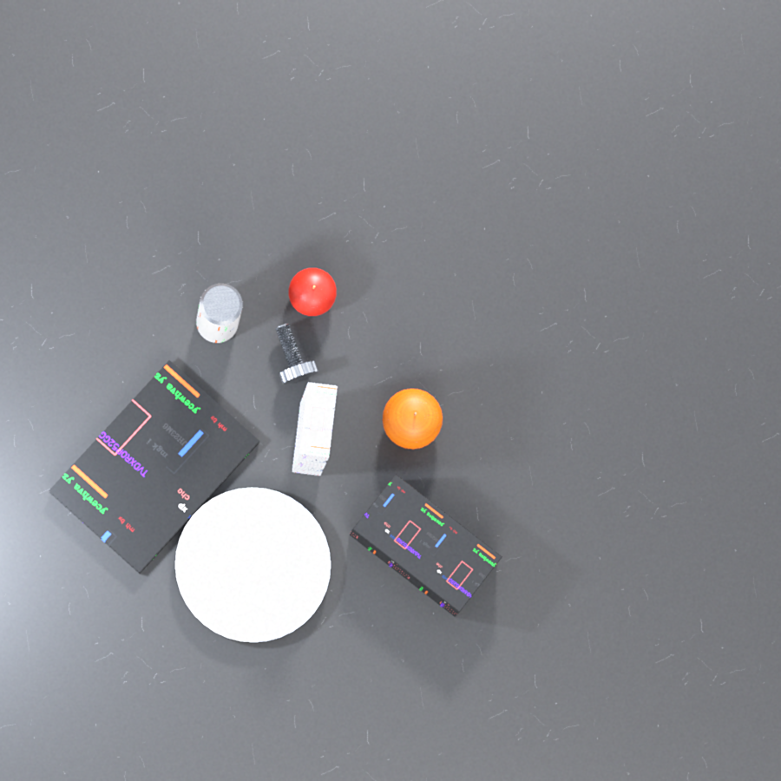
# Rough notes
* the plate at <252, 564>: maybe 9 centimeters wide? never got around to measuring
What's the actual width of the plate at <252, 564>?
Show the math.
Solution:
Depth ≈ 496.8 cm
Opposite edges: (198, 510), (307, 619)
Size in pixels = √((307 - 198)² + (619 - 510)²) = 154 px
Focal length ≈ 3960 px
Real size = depth × size in pixels / focal length = 496.8 × 154 / 3960 = 19.3 cm
